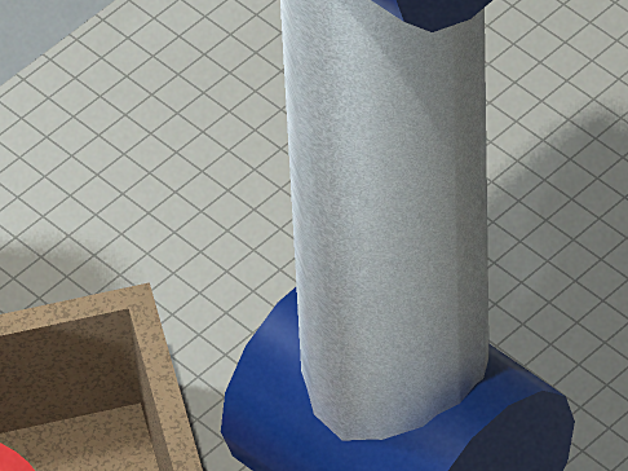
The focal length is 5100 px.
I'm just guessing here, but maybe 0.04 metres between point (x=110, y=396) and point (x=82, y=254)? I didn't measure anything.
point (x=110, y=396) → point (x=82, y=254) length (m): 0.1
